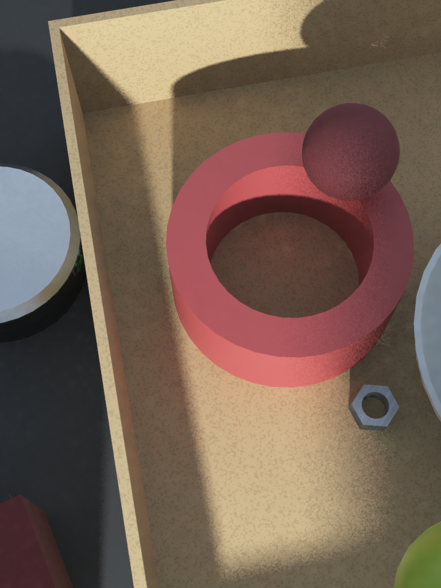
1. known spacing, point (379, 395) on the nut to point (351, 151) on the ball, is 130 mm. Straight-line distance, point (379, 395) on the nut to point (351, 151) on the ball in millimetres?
130 mm
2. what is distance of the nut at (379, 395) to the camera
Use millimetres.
457 mm
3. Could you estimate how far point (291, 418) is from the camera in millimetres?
460 mm
